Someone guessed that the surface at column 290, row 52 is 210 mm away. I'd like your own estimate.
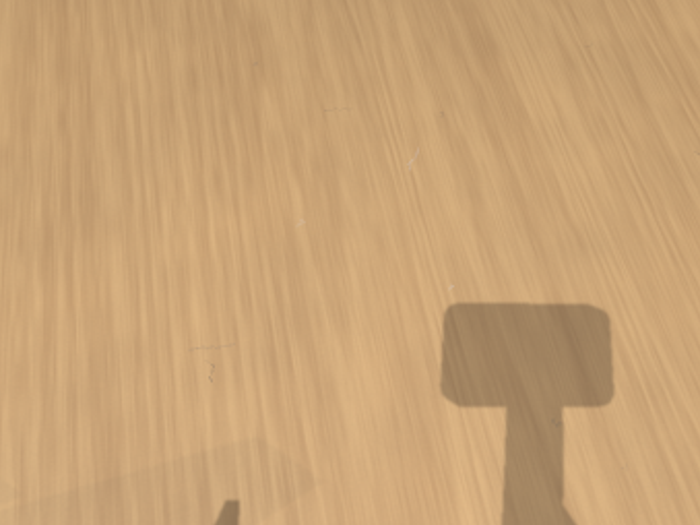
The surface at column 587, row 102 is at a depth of 219 mm.
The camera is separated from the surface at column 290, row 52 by 234 mm.
